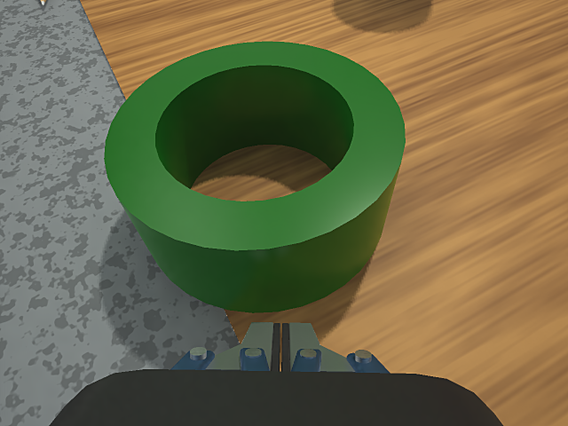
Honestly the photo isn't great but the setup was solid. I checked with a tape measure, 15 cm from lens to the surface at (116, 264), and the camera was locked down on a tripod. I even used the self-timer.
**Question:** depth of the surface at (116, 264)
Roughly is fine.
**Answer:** 15 cm from the camera.

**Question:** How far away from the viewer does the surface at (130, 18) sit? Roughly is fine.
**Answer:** That's 25 cm.

